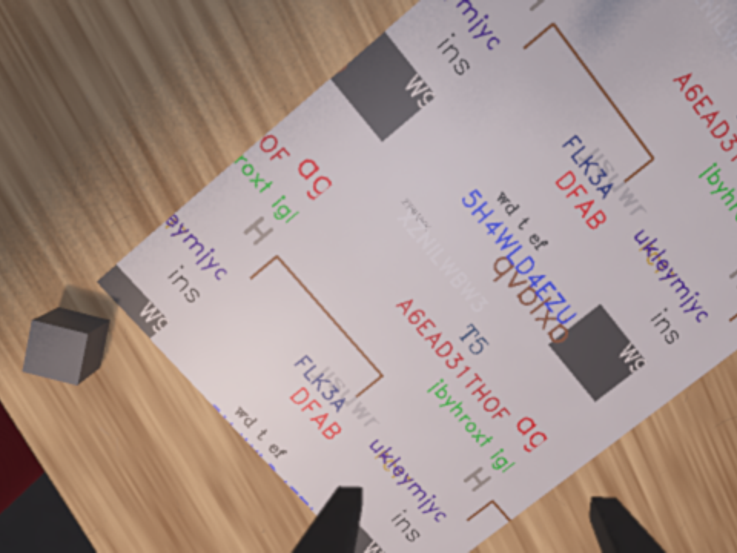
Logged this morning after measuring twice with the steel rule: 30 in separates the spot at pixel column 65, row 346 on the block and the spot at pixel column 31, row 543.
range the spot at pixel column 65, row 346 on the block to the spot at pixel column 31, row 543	30 in
